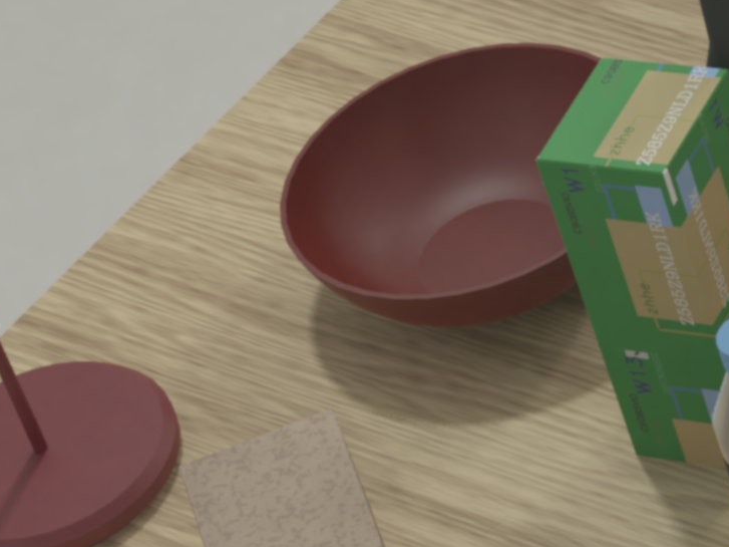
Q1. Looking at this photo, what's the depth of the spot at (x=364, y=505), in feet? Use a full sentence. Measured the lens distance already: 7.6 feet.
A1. The spot at (x=364, y=505) sits 7.6 feet from the camera.

